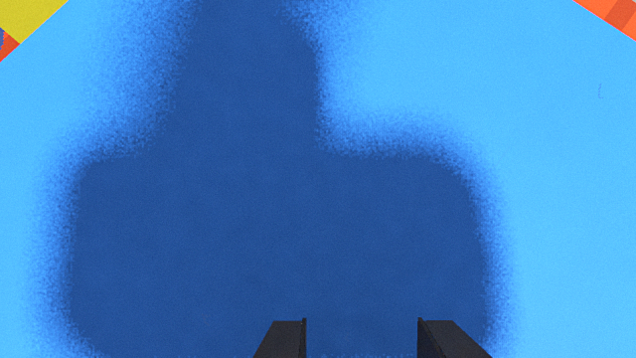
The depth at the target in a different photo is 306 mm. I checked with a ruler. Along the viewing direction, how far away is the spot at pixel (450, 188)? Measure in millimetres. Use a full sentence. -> The spot at pixel (450, 188) is at a depth of 104 mm.
